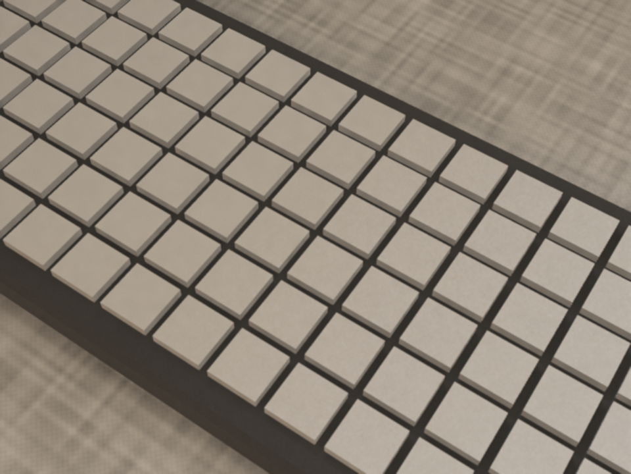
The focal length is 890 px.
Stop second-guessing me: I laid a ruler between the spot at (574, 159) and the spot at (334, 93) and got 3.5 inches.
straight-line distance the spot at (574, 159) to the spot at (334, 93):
3.5 inches.
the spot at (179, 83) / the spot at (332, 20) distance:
3.1 inches.
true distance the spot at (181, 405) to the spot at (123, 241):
2.2 inches.
